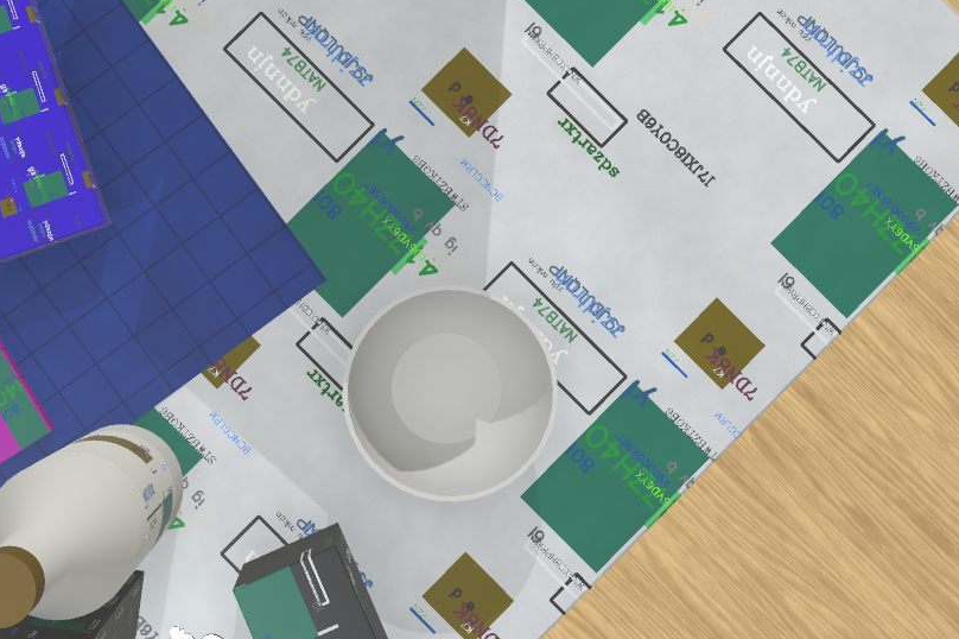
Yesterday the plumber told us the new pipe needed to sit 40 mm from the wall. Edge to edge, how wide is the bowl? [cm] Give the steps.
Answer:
Depth ≈ 85.9 cm
Opposite edges: (343, 393), (557, 393)
Span in the image = 557 − 343 = 214 px
Focal length ≈ 1450 px
Real span = depth × span in the image ÷ focal length = 85.9 × 214 ÷ 1450 = 12.7 cm
